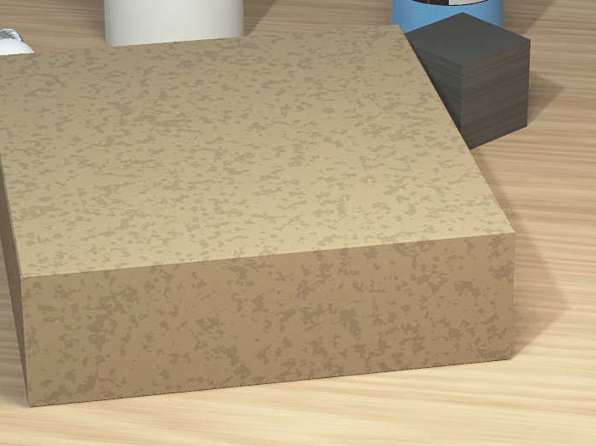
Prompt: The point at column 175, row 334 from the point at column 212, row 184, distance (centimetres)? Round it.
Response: They're about 8 cm apart.

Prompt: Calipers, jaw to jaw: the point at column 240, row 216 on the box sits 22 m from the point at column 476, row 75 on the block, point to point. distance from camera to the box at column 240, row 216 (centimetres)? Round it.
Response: I'd estimate 104 cm.

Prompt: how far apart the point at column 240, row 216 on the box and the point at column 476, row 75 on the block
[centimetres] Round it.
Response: About 22 cm, going by the photo. Is 22 m a typo?

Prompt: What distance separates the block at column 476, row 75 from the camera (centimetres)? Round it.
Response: Its depth is about 122 cm.

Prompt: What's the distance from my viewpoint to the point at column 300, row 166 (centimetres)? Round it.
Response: Estimated at 108 cm.

